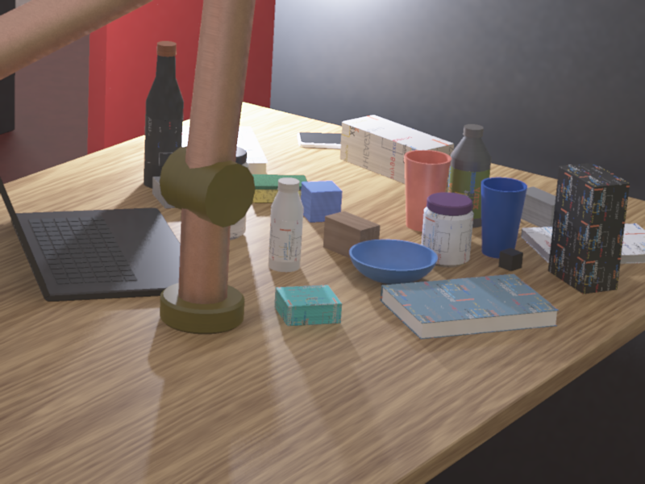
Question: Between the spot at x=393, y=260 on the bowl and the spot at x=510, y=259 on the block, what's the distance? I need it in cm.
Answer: Close to 17 cm.

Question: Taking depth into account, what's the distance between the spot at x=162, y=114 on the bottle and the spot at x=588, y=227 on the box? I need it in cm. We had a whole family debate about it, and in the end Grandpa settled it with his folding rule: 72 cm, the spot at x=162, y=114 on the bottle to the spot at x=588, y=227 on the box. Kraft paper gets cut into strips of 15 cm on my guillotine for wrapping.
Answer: The stated value is 72 cm.

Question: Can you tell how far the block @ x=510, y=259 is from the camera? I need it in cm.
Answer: Depth: 292 cm.

